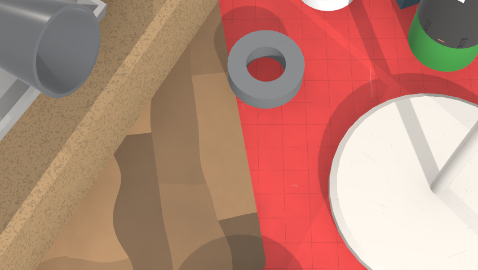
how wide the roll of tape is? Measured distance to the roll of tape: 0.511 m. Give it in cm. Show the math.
Distance from the camera = 51.1 cm (from the question)
Endpoints: (228, 69), (304, 69)
Span in pixels = 304 - 228 = 76 px
Focal length ≈ 800 px
Actual span = distance from the camera × span in pixels / focal length = 51.1 × 76 / 800 = 4.9 cm
